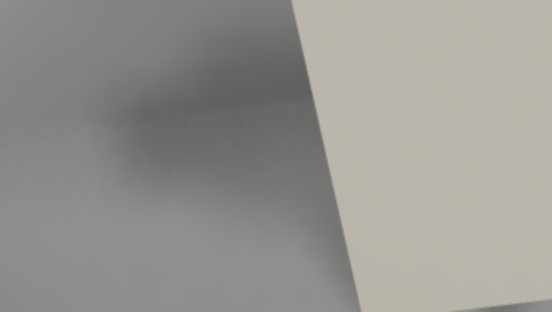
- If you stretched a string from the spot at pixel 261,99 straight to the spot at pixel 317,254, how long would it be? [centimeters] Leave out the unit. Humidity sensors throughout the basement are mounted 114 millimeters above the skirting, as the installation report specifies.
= 1.6
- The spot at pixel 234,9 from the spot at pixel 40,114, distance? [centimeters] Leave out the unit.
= 2.1
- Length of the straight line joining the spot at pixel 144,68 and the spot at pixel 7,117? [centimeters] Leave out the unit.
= 1.4
